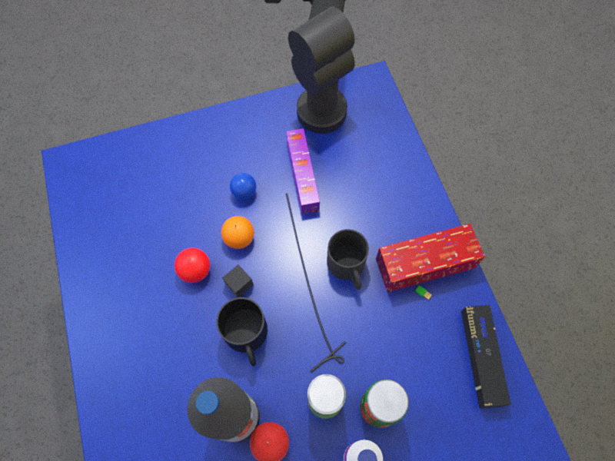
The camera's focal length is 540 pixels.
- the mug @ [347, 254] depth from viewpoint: 1138 millimeters
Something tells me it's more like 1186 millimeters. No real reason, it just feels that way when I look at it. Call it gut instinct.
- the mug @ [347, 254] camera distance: 1138 millimeters
